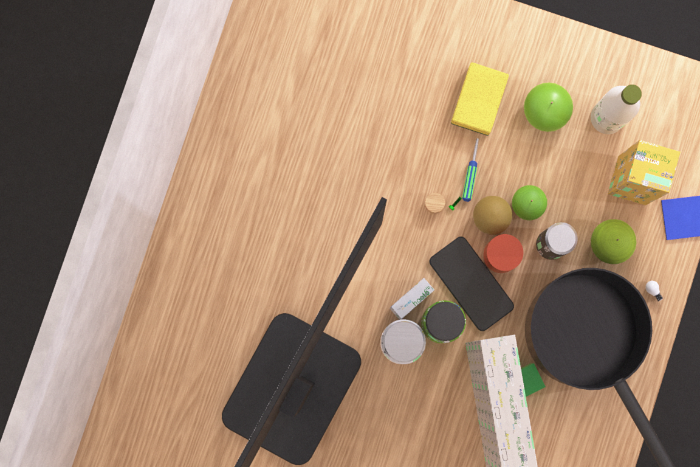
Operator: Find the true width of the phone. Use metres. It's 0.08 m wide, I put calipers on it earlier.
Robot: 0.08
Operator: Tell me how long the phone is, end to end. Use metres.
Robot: 0.17
